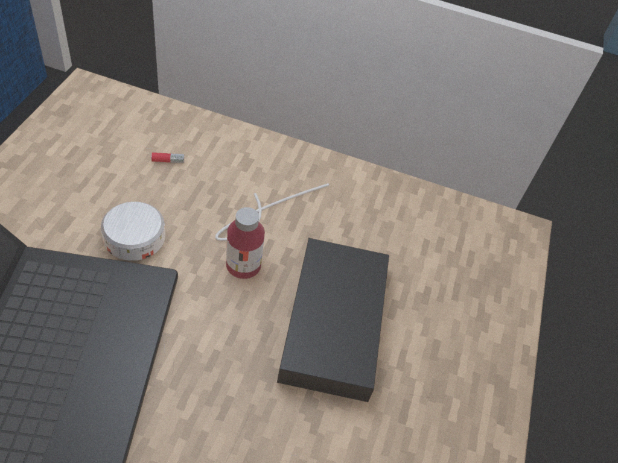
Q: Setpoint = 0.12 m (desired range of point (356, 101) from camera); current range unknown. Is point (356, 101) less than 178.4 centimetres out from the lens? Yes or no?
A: Yes.
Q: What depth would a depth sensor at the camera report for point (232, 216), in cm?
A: 96.6 centimetres.
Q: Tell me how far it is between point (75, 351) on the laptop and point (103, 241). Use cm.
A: 17.2 centimetres.
